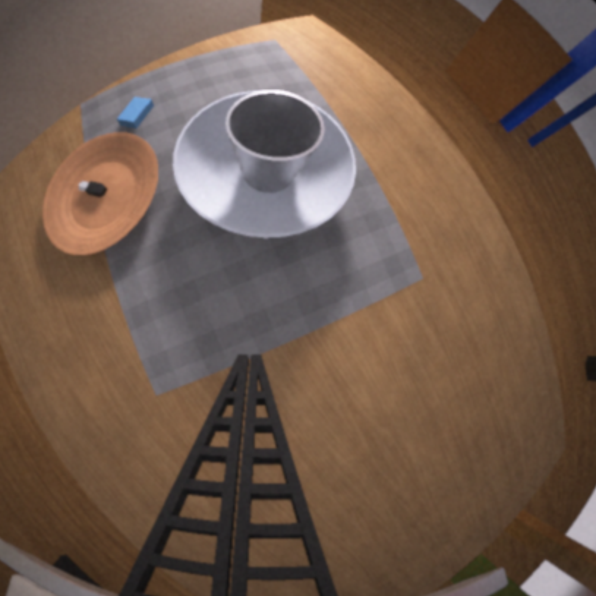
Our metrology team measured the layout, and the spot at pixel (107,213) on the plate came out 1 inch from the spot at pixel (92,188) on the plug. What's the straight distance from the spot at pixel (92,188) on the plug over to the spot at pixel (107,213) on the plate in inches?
1 inch
